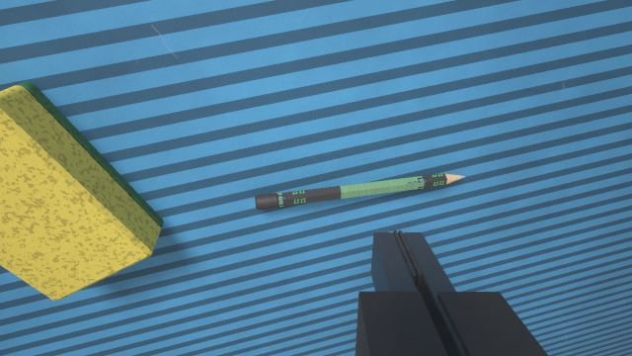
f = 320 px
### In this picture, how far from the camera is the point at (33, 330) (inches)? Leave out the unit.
8.4

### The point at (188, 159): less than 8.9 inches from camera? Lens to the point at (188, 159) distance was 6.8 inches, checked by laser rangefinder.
Yes

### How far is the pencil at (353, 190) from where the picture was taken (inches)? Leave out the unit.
7.6

